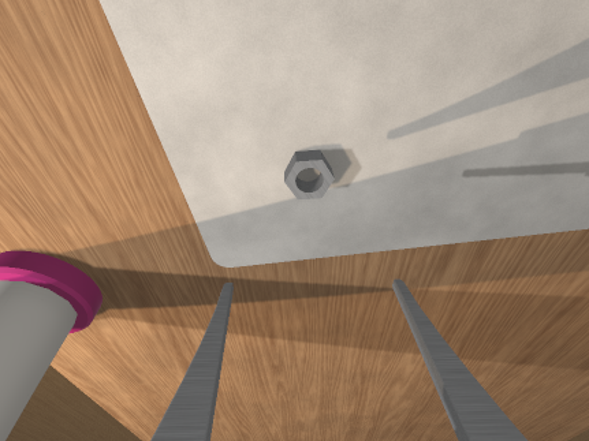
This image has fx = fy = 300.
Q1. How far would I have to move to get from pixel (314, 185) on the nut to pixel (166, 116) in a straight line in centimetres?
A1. The distance is about 9.4 centimeters.

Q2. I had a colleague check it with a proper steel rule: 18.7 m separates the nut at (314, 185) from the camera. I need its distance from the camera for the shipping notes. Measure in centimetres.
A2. That 18.7 m doesn't fit this picture. I'd estimate 18.7 centimeters.

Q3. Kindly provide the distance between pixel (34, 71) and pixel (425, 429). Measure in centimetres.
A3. Just about 66 centimeters.

